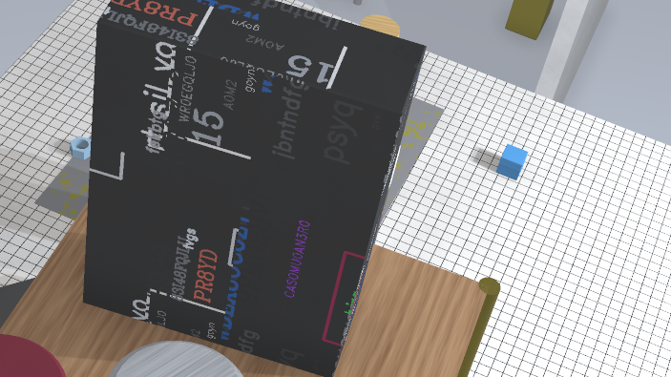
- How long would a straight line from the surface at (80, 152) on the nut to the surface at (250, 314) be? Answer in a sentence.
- Measured in 3D, the distance from the surface at (80, 152) on the nut to the surface at (250, 314) is 58.1 centimetres.
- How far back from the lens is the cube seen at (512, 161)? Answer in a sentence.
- The cube seen at (512, 161) sits 139.6 centimetres from the camera.
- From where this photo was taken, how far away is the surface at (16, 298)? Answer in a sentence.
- The z-distance from the camera to the surface at (16, 298) is 113.7 centimetres.
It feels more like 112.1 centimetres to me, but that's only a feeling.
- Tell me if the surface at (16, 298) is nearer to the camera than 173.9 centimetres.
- Yes
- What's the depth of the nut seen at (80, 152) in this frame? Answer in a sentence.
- Along the camera's viewing axis, the nut seen at (80, 152) is 132.5 centimetres out.
